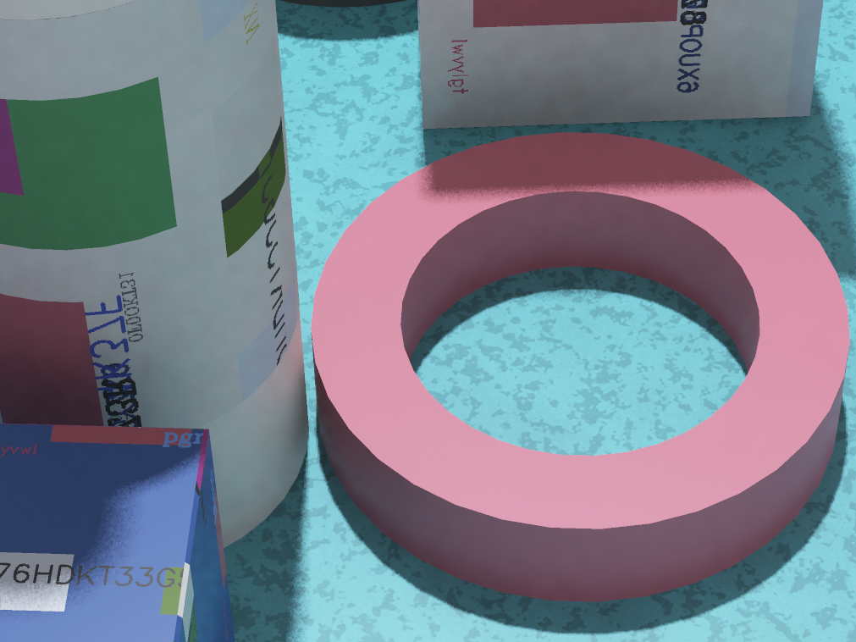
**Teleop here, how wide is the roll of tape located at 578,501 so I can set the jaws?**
4.3 inches.

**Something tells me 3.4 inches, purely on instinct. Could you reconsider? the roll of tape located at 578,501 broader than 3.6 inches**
Yes.

